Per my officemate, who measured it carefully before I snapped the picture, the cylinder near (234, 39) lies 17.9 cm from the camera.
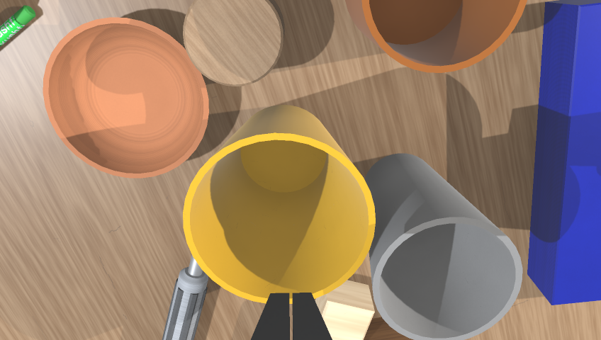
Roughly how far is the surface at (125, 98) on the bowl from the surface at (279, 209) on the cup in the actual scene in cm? 8.3 cm
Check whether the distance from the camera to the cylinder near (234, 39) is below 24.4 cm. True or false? true
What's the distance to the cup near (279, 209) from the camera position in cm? 21.7 cm
